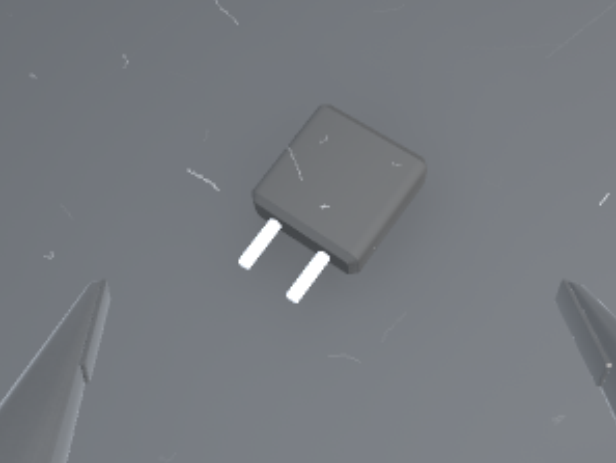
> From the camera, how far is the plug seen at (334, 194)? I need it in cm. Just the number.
21.6
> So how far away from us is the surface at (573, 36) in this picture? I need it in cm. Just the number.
24.9
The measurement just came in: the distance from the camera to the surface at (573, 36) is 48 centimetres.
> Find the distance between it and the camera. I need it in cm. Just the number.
48
